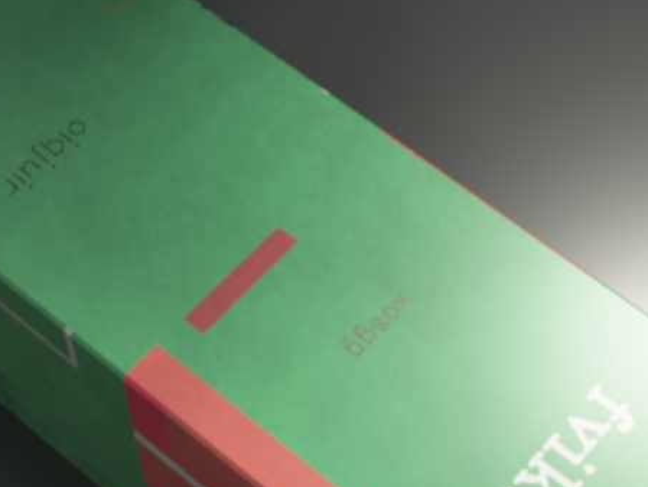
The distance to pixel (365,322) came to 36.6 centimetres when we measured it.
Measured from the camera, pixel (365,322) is 36.6 centimetres away.
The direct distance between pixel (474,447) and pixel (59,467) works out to 14.5 centimetres.
